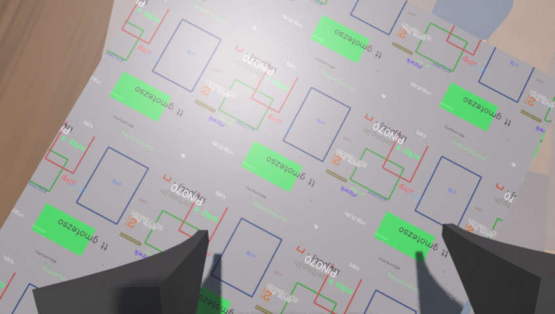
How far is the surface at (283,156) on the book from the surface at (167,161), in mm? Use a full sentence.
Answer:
Measured point to point, the surface at (283,156) on the book and the surface at (167,161) are 42 mm apart.
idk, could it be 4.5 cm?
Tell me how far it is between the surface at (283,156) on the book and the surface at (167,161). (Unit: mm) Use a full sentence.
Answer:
Measured in 3D, the distance from the surface at (283,156) on the book to the surface at (167,161) is 42 mm.
